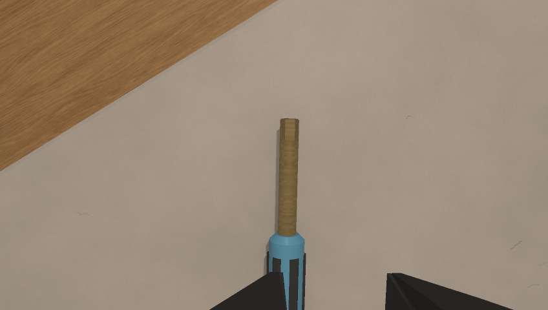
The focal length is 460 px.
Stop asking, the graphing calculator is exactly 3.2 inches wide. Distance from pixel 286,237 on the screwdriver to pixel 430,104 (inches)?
3.8 inches
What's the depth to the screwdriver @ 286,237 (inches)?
8.6 inches
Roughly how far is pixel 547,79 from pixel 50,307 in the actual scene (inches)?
10.8 inches
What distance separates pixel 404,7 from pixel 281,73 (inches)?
2.6 inches
